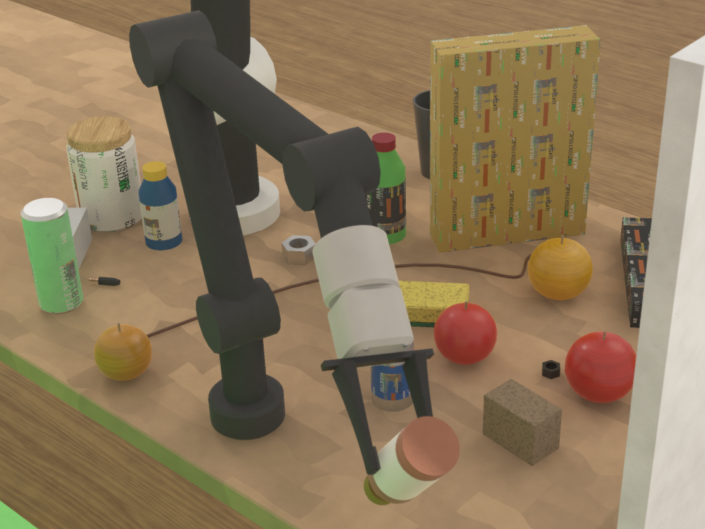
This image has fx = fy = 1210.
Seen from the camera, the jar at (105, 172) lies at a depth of 1564 mm.
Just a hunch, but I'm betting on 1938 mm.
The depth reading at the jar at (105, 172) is 1564 mm.
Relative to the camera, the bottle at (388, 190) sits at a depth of 1526 mm.
